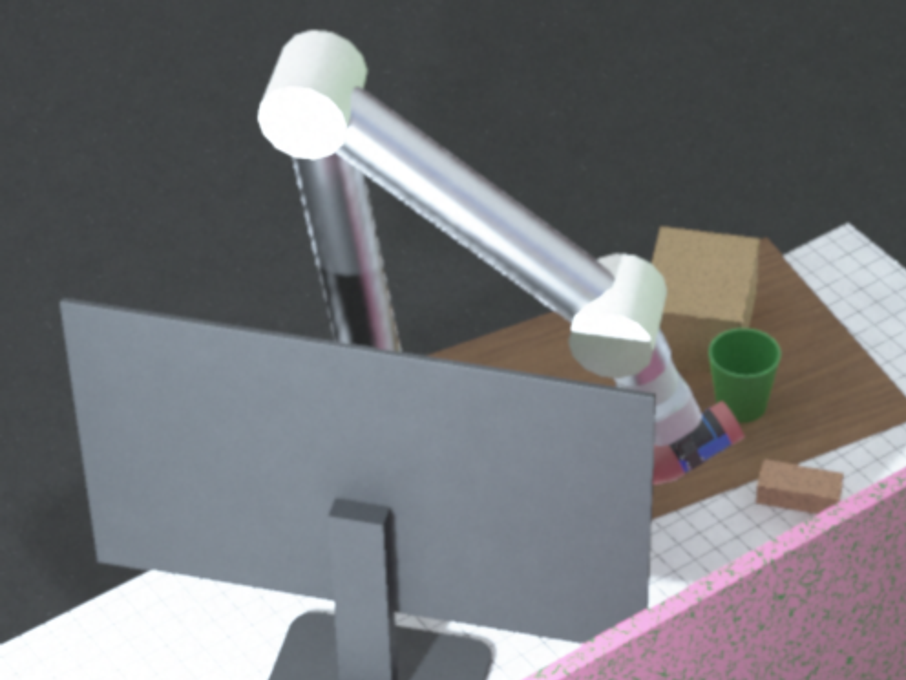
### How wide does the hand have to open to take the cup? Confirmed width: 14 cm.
14 cm

